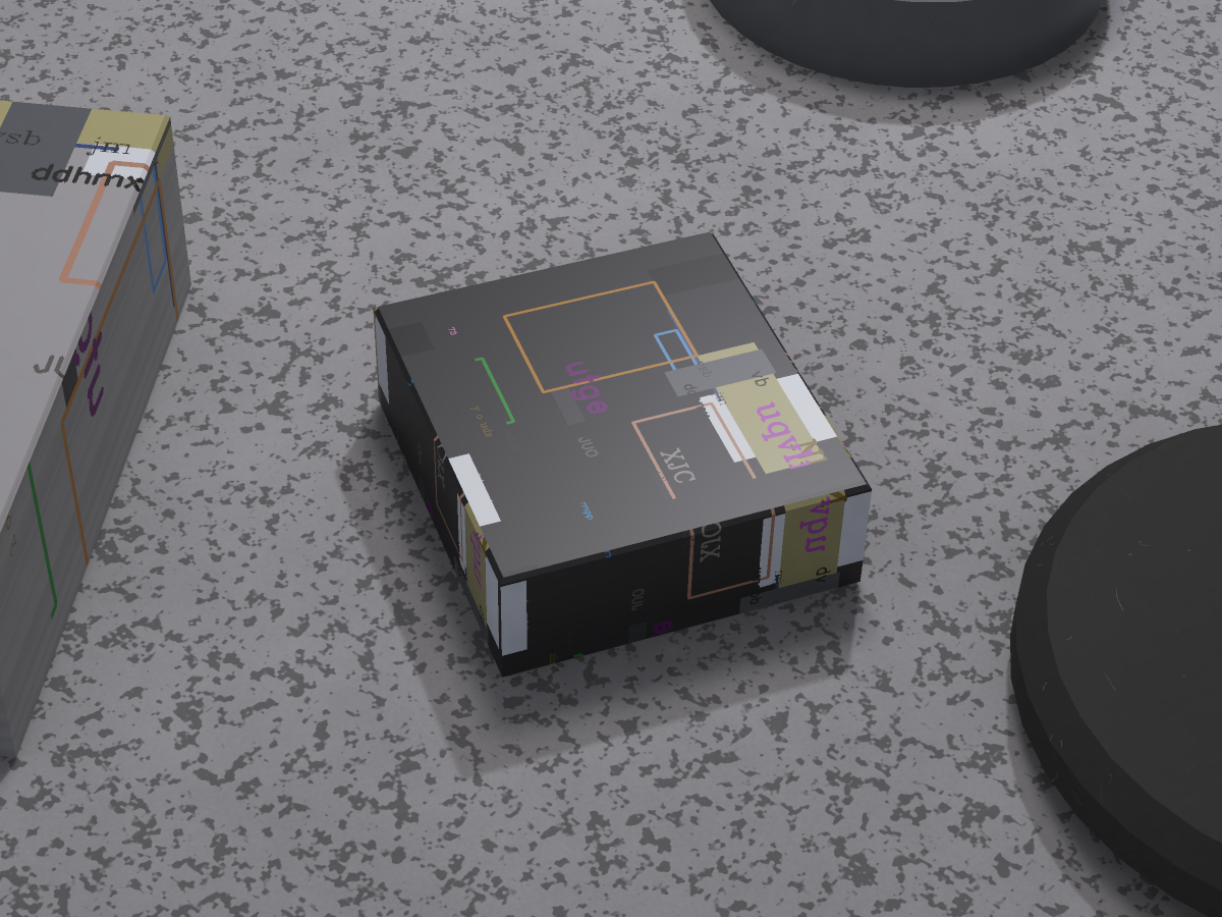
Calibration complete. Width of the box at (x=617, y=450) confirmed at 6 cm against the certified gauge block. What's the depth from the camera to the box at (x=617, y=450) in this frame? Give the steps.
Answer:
True span = 6.0 cm (given)
Opposite edges: (421, 496), (812, 392)
Span in the image = √((812 − 421)² + (496 − 392)²) = 405 px
Focal length ≈ 2570 px
Distance = focal length × true span / span in the image = 2570 × 6.0 / 405 = 38.1 cm
